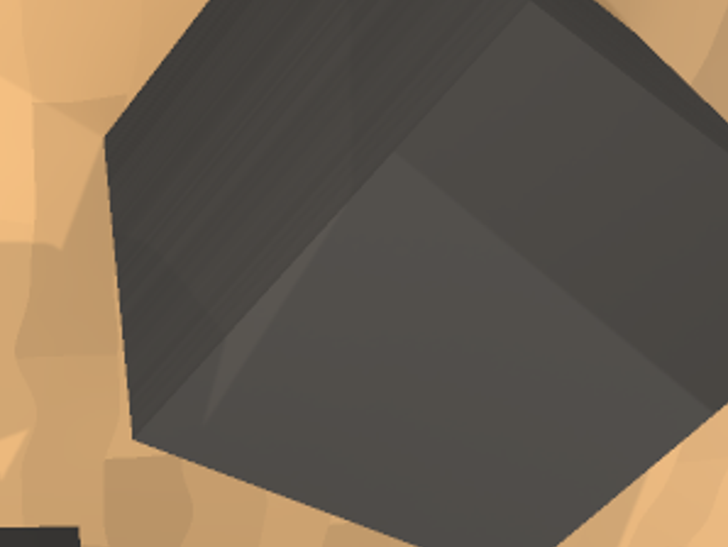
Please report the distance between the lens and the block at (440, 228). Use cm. 8 cm.
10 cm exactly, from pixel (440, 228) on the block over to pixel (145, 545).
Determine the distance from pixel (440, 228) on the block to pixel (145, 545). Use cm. 10 cm.
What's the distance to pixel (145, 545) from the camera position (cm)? 15.6 cm.
